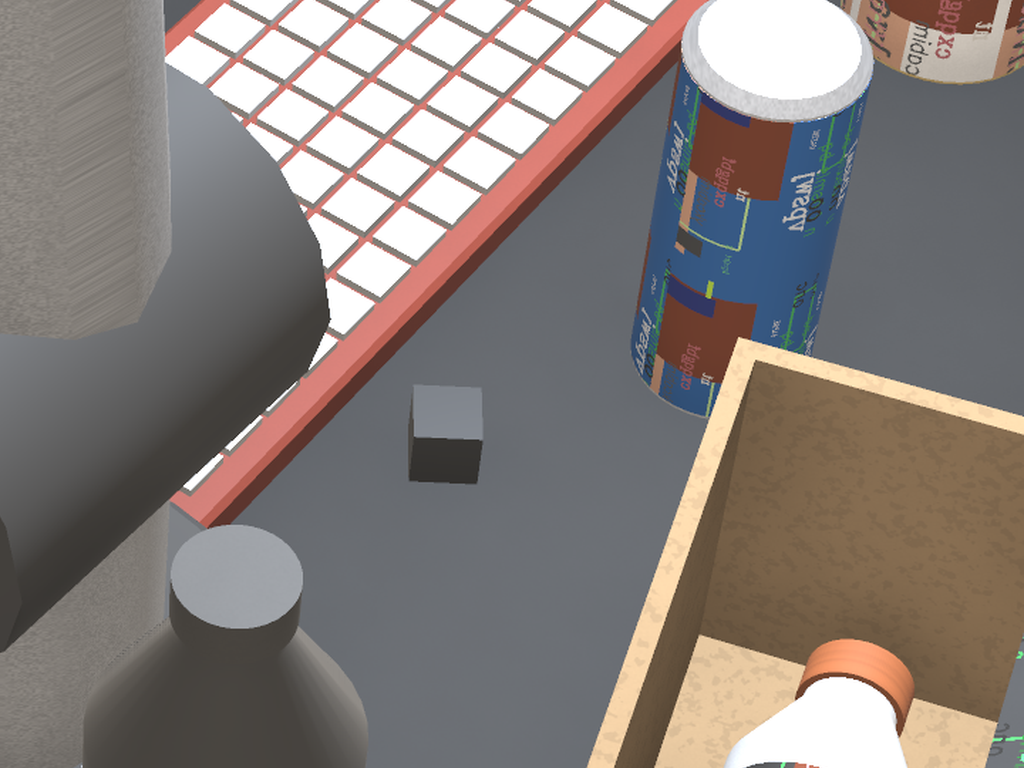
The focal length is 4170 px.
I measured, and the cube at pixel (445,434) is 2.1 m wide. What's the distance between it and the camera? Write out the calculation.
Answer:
2.1 m can't be right, so I'll go by the picture.
Physical size ≈ 2.1 cm
Edges: (408, 432), (482, 436)
Size in the image = sqrt((482 - 408)^2 + (436 - 432)^2) = 74 px
Distance from the camera = focal length * physical size / size in the image = 4170 * 2.1 / 74 = 118.3 cm
